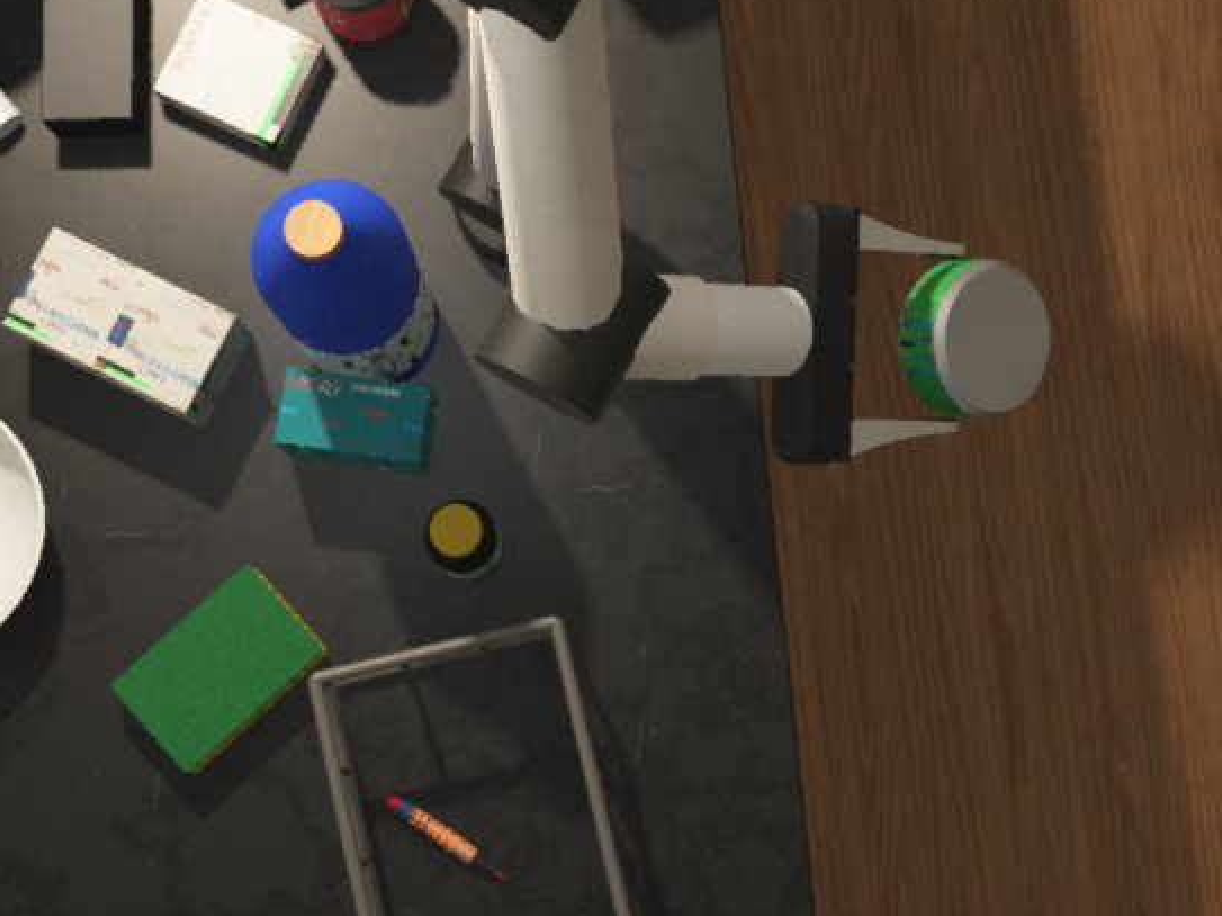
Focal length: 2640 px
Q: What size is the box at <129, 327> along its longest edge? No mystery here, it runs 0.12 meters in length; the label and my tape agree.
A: 0.12 meters.
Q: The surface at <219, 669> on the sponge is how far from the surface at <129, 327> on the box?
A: 0.19 meters.
